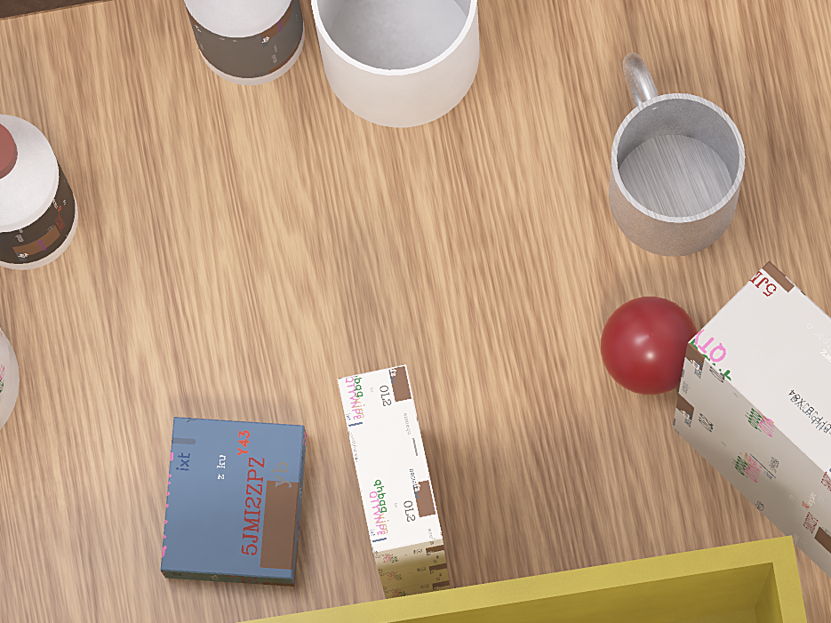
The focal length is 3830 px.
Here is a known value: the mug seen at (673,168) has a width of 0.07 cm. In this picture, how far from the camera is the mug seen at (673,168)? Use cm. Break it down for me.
0.07 cm can't be right, so I'll go by the picture.
Actual span: about 7.4 cm
Edges: (611, 149), (744, 166)
Span in pixels = sqrt((744 - 611)^2 + (166 - 149)^2) = 134 px
Depth = focal length * actual span / span in pixels = 3830 * 7.4 / 134 = 211.5 cm
